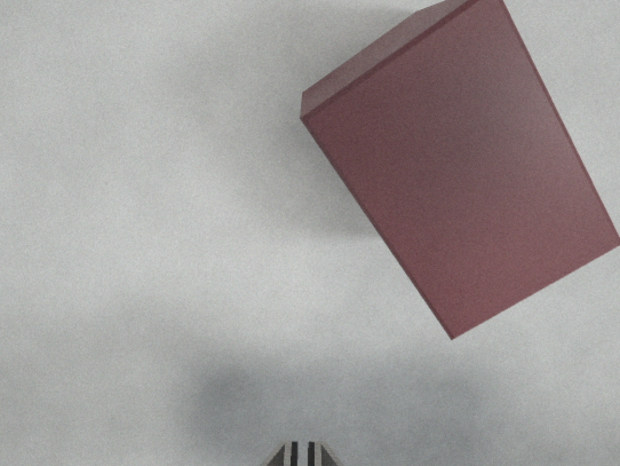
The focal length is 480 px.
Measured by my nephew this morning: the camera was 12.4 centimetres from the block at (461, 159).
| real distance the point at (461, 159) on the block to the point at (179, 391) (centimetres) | 19.9 |
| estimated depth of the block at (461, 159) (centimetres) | 12.4 |
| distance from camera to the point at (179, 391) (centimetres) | 25.5 |
